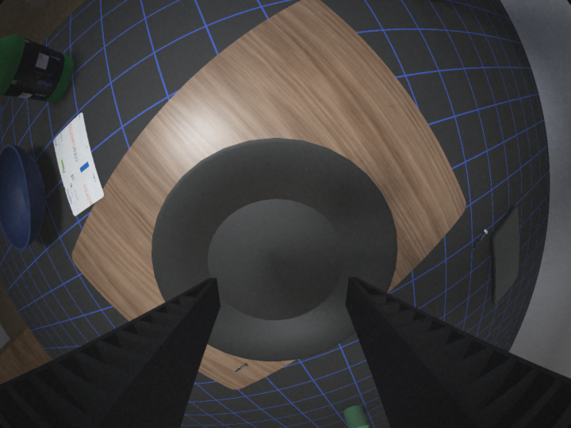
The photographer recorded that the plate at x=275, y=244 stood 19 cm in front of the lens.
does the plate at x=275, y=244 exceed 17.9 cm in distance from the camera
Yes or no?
Yes.
